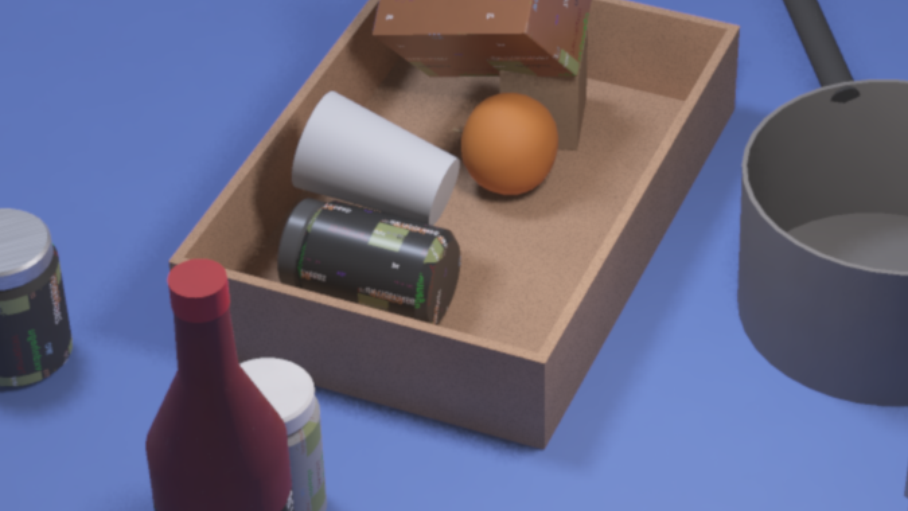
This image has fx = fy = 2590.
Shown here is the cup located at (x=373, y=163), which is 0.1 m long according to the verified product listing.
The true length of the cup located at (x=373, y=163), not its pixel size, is 0.1 m.
